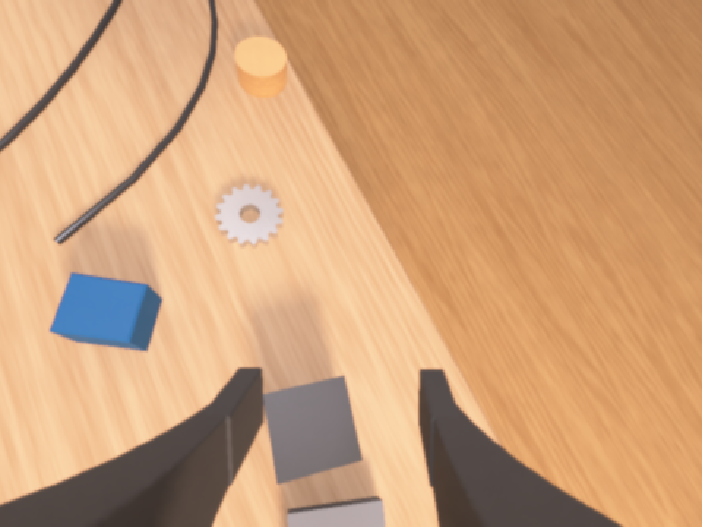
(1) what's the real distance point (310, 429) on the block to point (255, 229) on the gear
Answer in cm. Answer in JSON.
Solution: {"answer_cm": 12.7}
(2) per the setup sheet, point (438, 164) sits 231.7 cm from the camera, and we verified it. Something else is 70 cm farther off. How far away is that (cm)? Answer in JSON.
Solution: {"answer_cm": 301.7}
